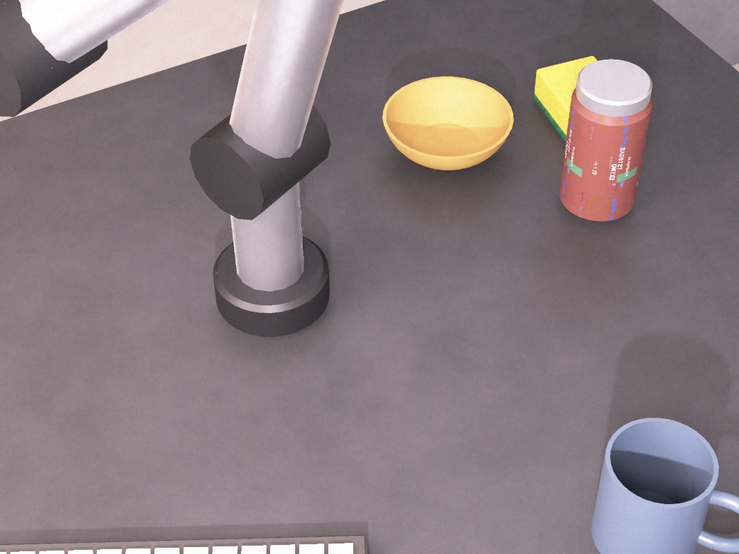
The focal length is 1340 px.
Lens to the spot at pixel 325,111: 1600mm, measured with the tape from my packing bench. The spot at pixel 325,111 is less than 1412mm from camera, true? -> no
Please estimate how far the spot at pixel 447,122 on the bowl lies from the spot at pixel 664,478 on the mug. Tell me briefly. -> It comes to 554mm.
